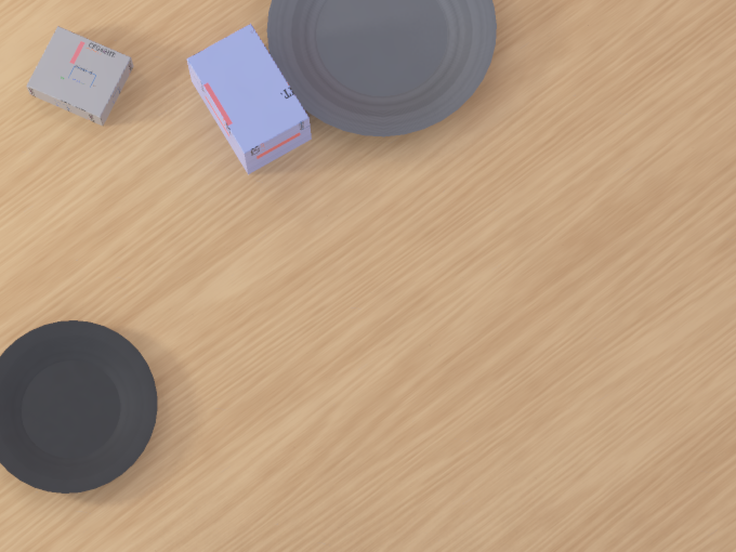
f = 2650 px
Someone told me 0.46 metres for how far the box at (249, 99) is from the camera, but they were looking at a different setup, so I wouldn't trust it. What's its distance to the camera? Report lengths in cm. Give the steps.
Physical size ≈ 8.2 cm
Endpoints: (214, 119), (284, 77)
Size in pixels = sqrt((284 - 214)^2 + (119 - 77)^2) = 82 px
Depth = focal length * physical size / size in pixels = 2650 * 8.2 / 82 = 265.0 cm
